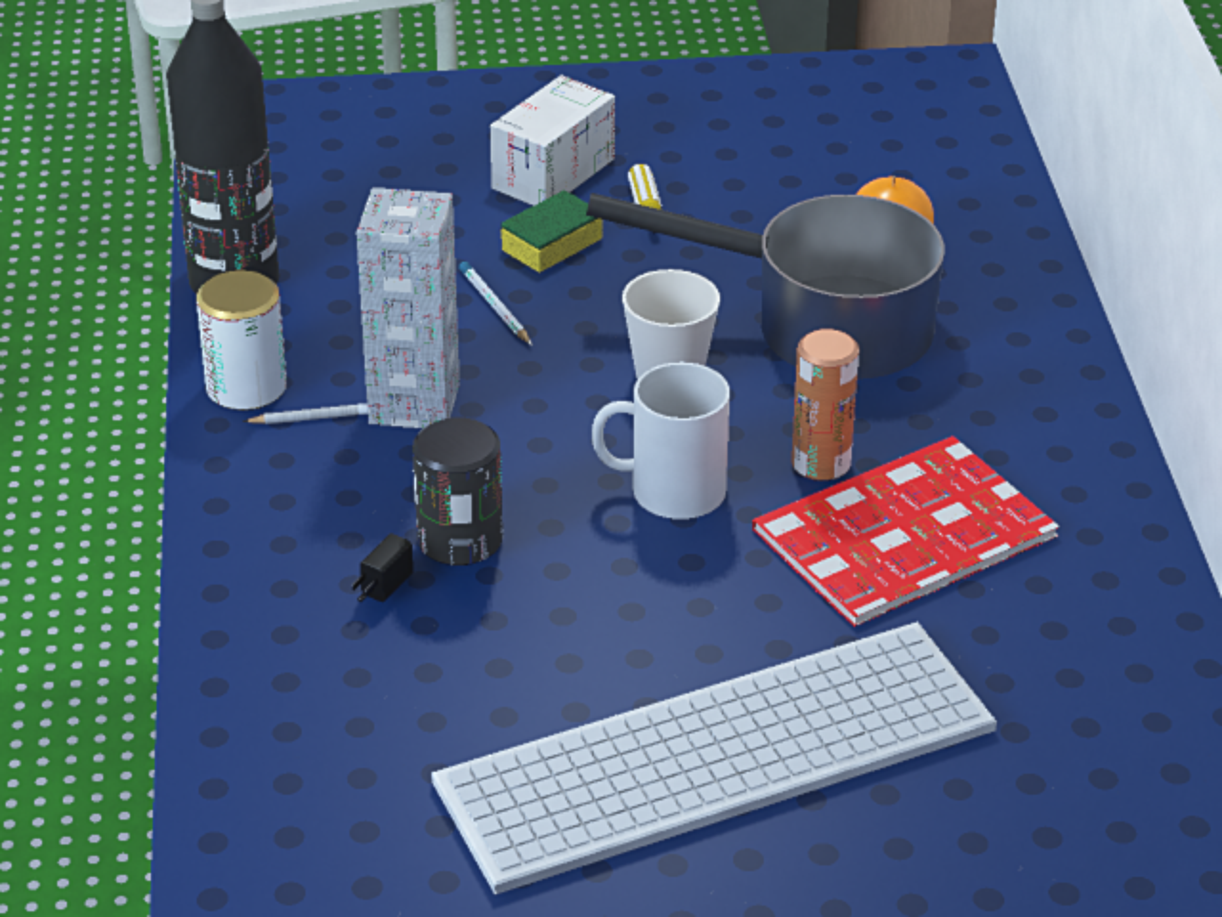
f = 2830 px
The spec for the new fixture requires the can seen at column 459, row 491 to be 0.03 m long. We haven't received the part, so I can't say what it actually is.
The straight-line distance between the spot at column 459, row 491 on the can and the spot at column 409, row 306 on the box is 0.21 m.
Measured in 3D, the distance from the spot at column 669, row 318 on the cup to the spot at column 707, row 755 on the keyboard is 0.56 m.
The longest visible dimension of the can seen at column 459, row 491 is 0.13 m.
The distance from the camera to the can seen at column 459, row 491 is 2.37 m.
